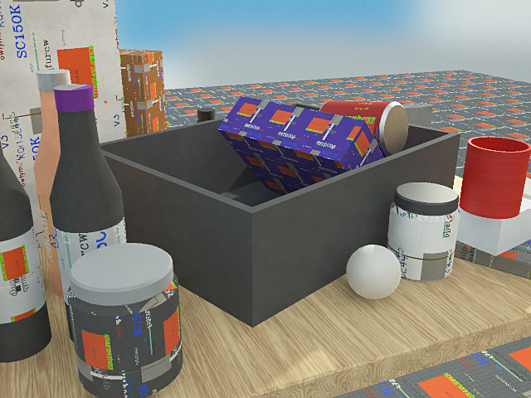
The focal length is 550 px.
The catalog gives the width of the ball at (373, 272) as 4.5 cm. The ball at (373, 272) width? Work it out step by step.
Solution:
True span = 4.5 cm, as given
Answer: 4.5 cm
